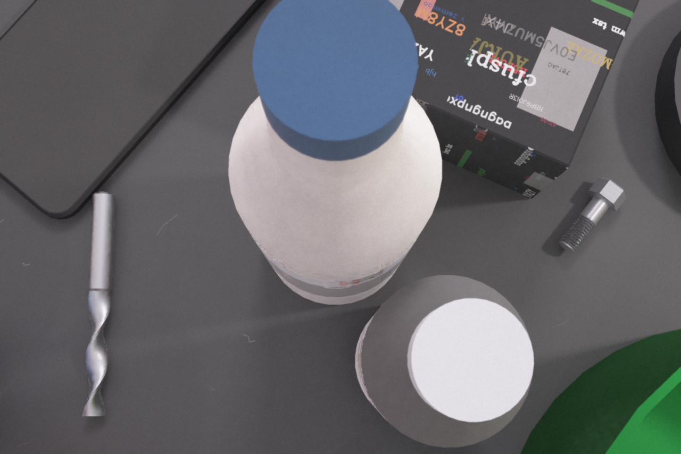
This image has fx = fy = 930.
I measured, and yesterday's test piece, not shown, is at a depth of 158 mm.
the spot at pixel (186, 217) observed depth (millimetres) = 397
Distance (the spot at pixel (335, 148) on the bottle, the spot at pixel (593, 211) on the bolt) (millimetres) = 242
